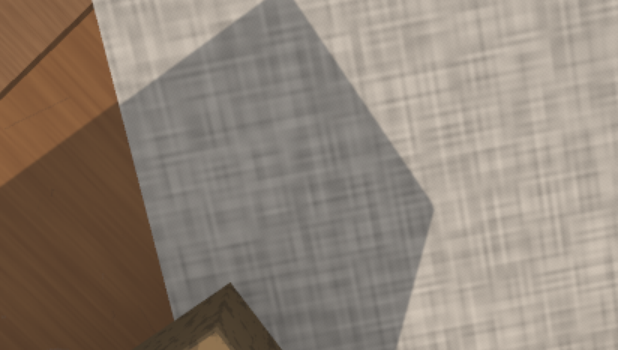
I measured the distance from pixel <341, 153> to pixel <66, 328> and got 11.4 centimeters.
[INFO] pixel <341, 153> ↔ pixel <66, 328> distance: 11.4 centimeters
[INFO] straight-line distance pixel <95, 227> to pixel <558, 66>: 16.4 centimeters
